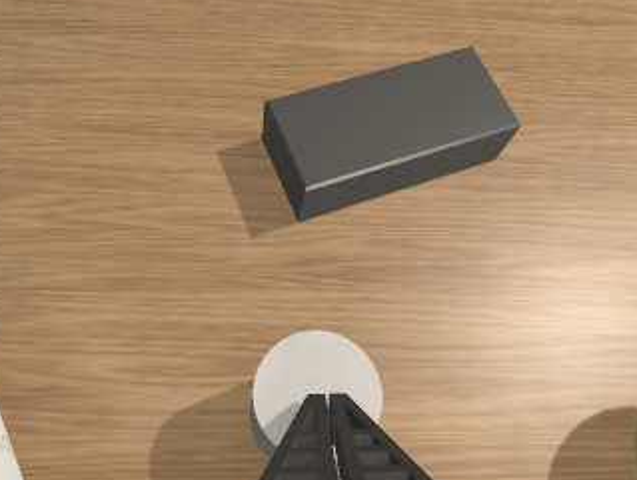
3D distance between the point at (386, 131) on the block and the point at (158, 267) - 10.4 centimetres
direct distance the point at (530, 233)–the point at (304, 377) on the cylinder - 13.4 centimetres
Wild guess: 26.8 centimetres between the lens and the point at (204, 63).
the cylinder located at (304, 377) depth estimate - 16.6 centimetres
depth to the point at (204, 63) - 26.6 centimetres
